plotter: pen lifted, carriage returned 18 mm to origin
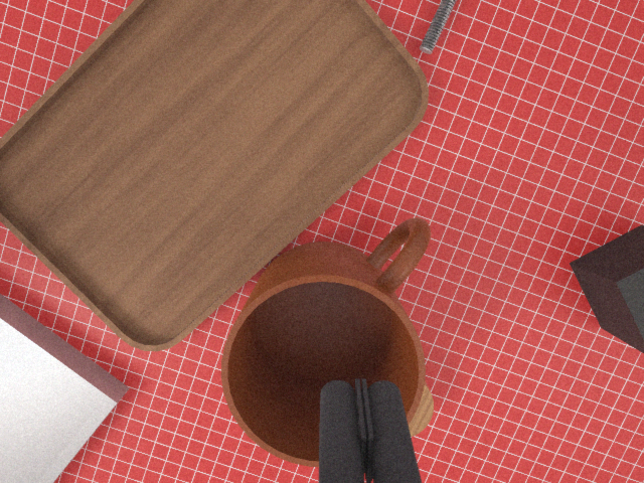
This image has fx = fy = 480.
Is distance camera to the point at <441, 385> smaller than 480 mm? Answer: Yep
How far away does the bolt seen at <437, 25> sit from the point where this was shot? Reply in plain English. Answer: The bolt seen at <437, 25> sits 260 mm from the camera.
